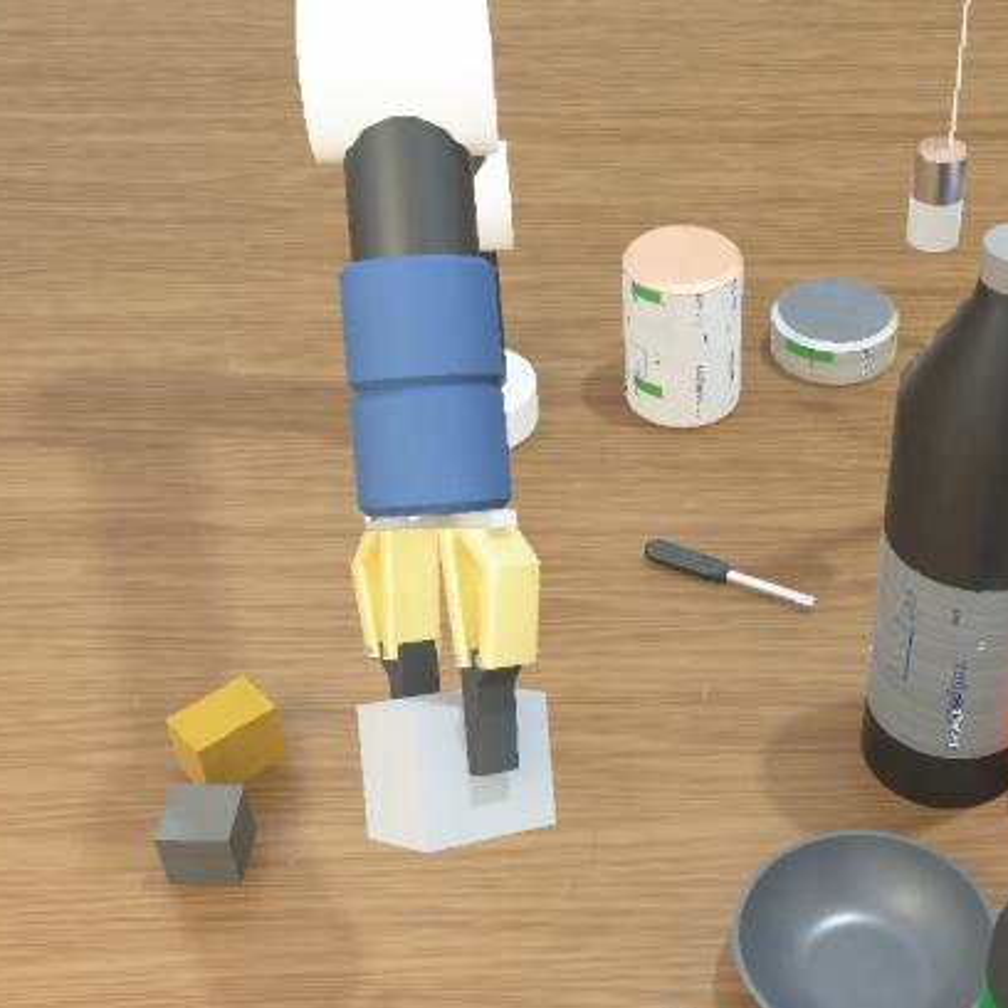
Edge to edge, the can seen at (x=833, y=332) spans 8 centimeters.
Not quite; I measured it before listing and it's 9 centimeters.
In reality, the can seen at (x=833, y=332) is 9 centimeters wide.
